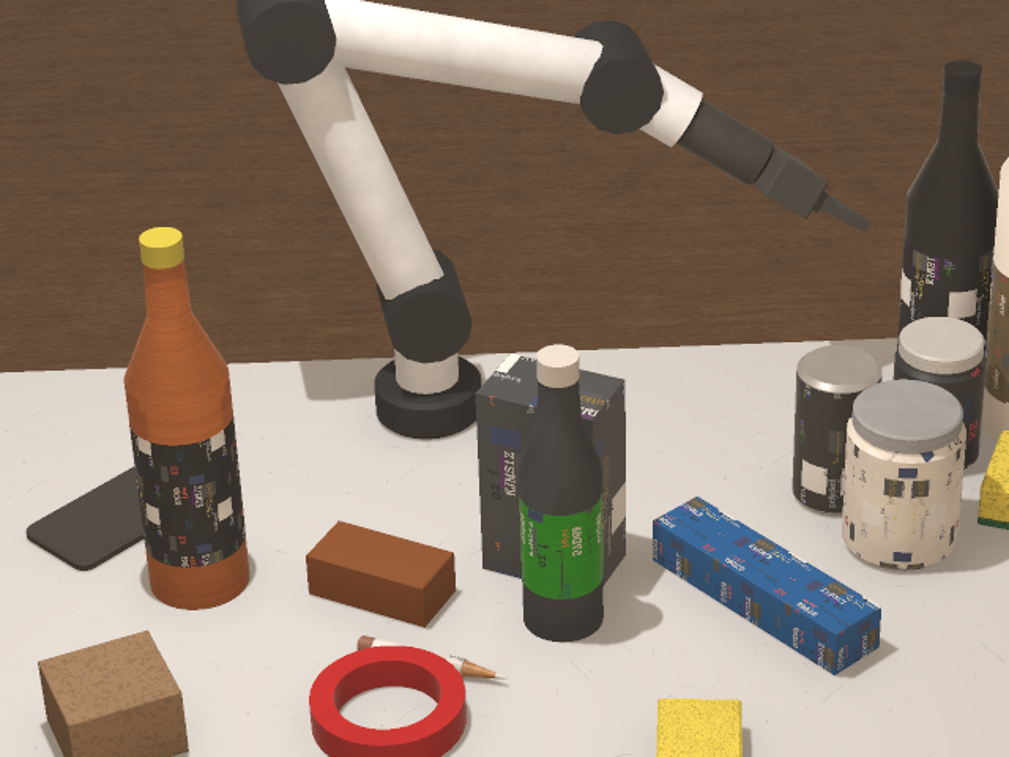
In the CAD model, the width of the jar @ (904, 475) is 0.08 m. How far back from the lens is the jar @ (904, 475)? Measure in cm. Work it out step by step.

Actual size = 8.0 cm (your figure)
Edge pixels: (846, 471), (962, 478)
Apparent size = sqrt((962 - 846)^2 + (478 - 471)^2) = 116 px
Focal length ≈ 2600 px
Distance from the camera = focal length * actual size / apparent size = 2600 * 8.0 / 116 = 179.3 cm
